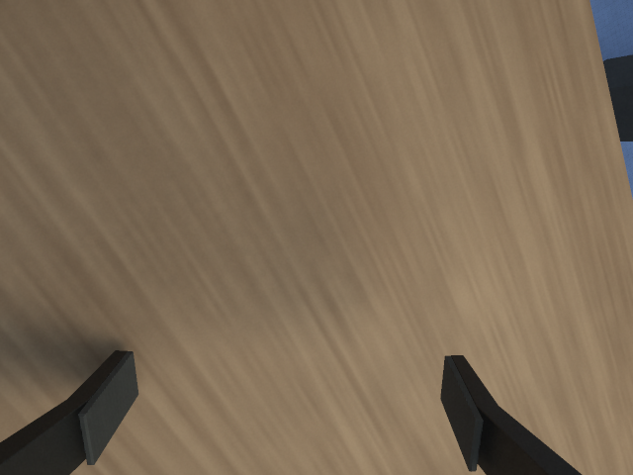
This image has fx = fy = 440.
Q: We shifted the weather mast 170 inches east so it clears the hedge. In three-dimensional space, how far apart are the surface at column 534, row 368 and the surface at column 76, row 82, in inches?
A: Roughly 8.5 inches.
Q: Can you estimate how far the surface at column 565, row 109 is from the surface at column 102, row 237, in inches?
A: Straight line: 7.2 inches.
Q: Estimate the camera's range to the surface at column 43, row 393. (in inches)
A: Its depth is about 5.3 inches.
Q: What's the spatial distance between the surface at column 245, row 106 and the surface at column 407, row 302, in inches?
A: 3.8 inches
